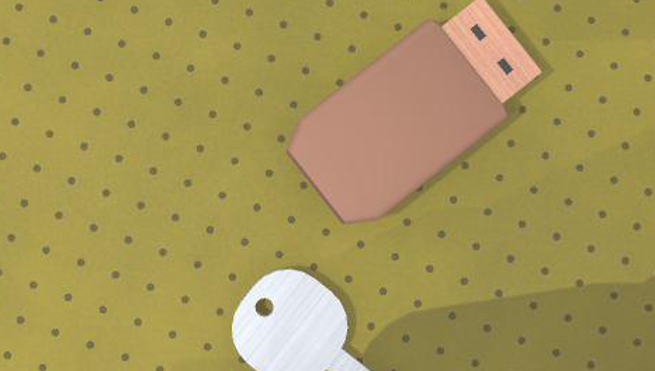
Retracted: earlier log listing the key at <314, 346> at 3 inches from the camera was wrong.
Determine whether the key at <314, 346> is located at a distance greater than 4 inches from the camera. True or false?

true

